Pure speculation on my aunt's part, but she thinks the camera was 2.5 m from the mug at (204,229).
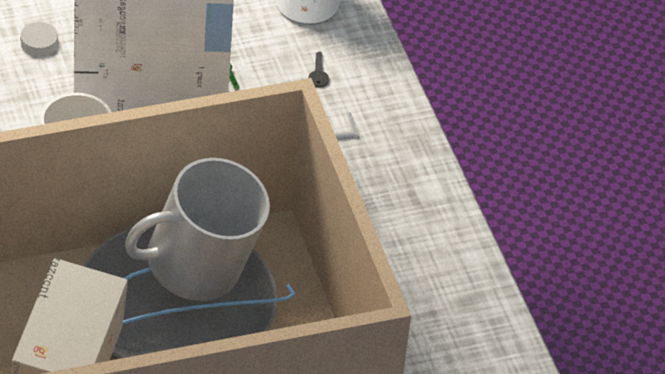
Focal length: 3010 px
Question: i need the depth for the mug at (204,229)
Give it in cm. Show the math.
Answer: True span ≈ 13.4 cm
Opposite edges: (160, 283), (254, 174)
Span in the image = √((254 - 160)² + (283 - 174)²) = 144 px
Depth = focal length · true span / span in the image = 3010 · 13.4 / 144 = 280.1 cm
